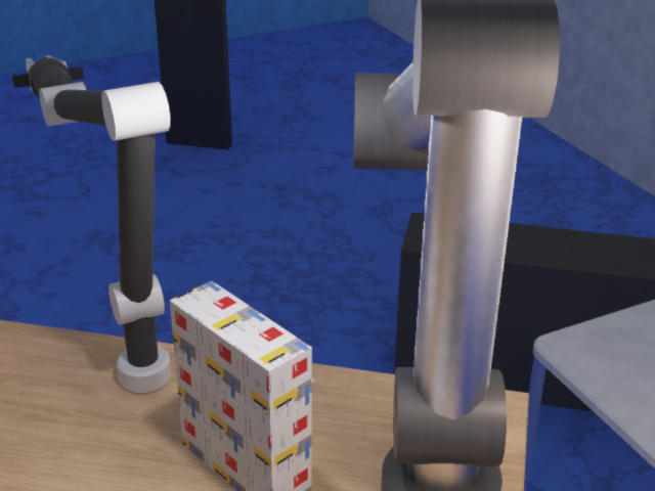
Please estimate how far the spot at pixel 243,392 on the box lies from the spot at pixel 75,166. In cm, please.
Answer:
276.7 cm
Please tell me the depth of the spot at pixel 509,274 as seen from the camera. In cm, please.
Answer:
235.6 cm
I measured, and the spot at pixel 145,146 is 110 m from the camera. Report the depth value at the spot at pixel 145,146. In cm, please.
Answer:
110 m can't be right. It looks like about 105.4 cm.
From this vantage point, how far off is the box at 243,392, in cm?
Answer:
106.5 cm
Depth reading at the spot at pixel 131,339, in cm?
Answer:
128 cm
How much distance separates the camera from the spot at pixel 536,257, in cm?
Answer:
235.5 cm
